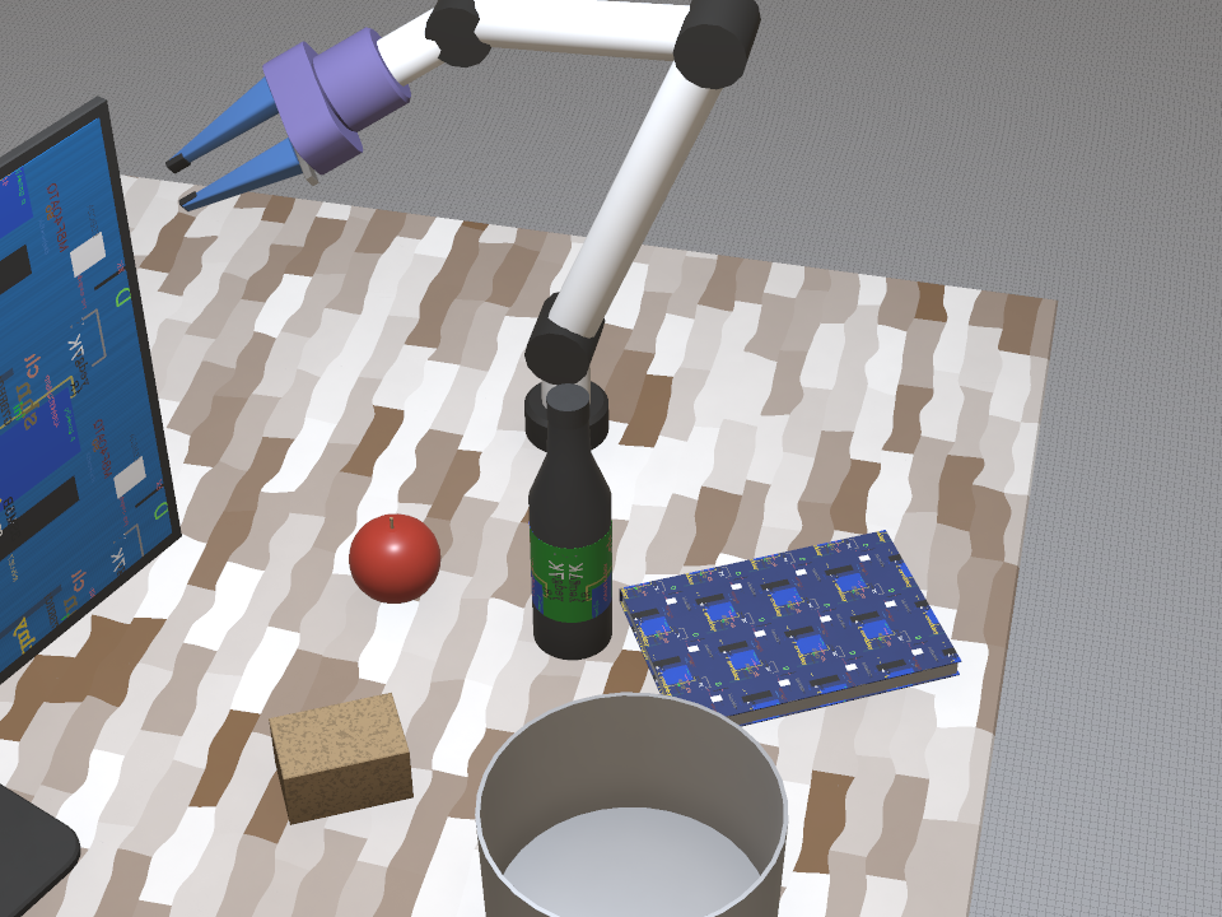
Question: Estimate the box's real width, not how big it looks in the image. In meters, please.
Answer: 0.09m

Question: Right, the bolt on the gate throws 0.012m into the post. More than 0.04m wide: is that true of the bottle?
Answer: yes

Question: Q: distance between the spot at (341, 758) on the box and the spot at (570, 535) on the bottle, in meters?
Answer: 0.22m

